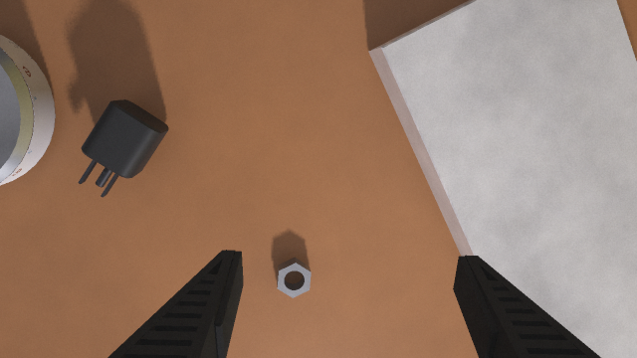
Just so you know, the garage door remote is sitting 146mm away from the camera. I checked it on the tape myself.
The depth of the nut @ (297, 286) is 297mm.
